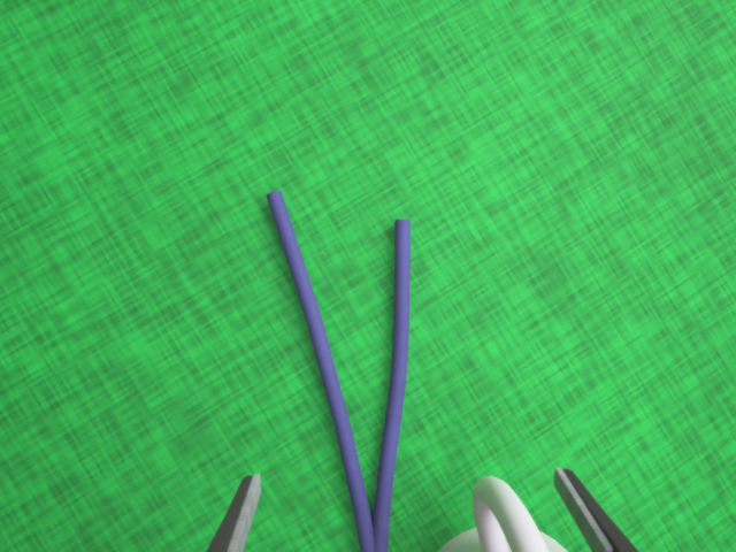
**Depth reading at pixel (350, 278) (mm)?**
220 millimetres.

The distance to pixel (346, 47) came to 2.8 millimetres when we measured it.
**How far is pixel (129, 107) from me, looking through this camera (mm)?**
217 millimetres, roughly.

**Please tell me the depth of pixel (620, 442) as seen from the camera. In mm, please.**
225 millimetres.

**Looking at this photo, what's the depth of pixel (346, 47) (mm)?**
About 226 millimetres, going by the photo. Is 2.8 millimetres a typo?

